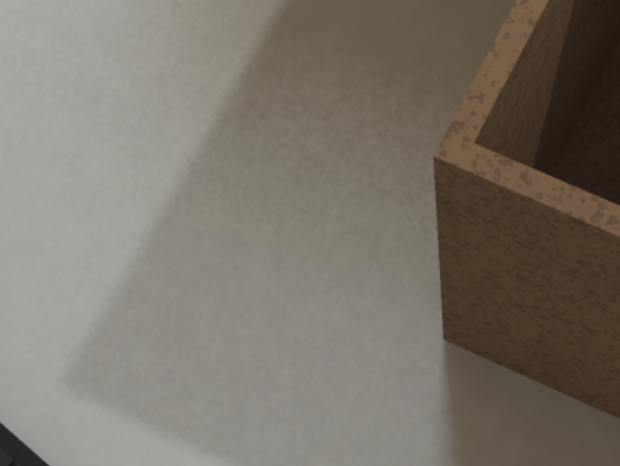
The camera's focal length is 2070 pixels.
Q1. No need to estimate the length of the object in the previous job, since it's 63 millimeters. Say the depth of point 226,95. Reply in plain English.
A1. Estimated at 1100 millimeters.

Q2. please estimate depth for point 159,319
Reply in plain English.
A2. I'd say 1054 millimeters.

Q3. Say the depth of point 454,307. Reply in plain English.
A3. Maybe 986 millimeters.

